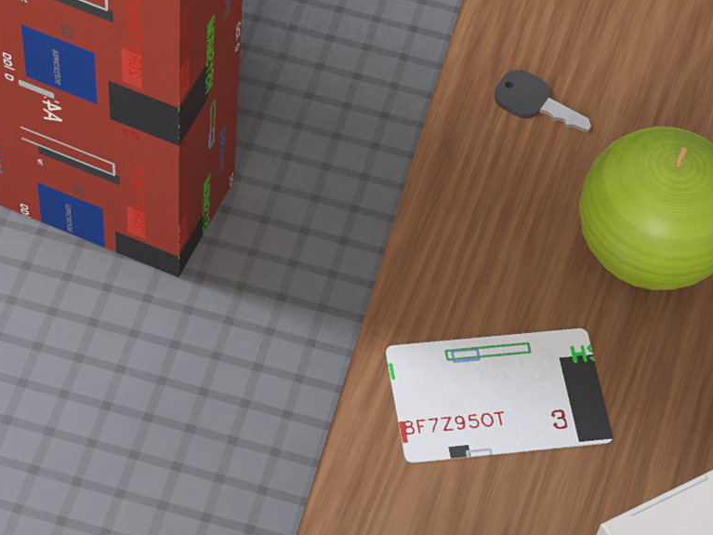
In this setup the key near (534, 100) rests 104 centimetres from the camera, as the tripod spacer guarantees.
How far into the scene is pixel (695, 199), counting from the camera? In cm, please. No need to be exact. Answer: 93 centimetres
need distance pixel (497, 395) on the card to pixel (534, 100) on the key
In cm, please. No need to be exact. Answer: 18 centimetres
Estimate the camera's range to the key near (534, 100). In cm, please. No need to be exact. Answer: 104 centimetres
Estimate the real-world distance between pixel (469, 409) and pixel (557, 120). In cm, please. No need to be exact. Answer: 19 centimetres
